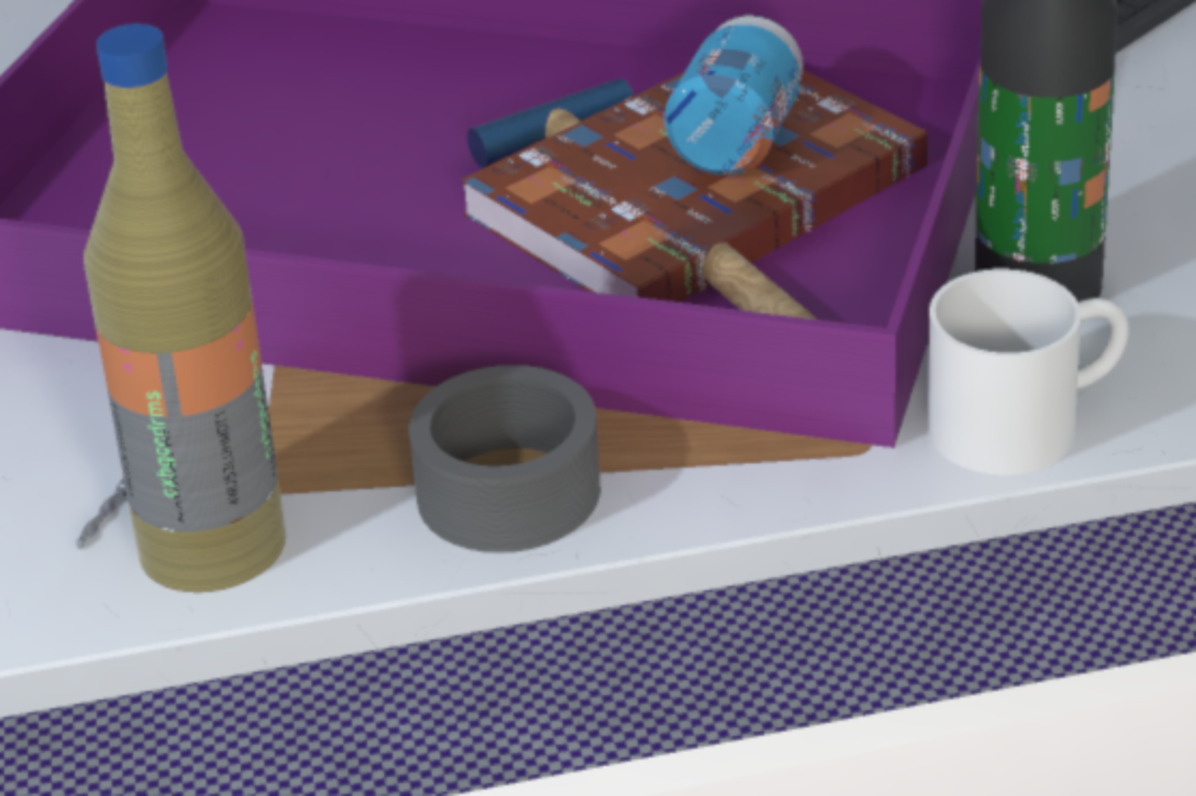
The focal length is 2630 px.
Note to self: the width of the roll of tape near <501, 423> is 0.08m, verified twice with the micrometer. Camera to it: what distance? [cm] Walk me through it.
Real size = 8.0 cm, as given
Endpoints: (413, 469), (598, 448)
Size in the image = sqrt((598 - 413)**2 + (469 - 448)**2) = 186 px
Distance = focal length * real size / size in the image = 2630 * 8.0 / 186 = 113.1 cm
